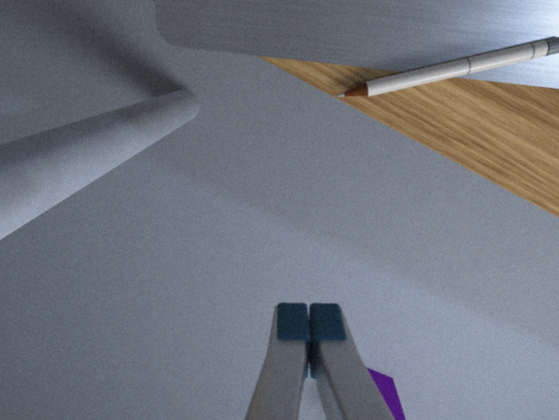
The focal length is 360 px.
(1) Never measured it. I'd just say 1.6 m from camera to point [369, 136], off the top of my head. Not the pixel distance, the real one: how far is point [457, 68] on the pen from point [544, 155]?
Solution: 0.086 m
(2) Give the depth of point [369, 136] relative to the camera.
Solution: 1.112 m
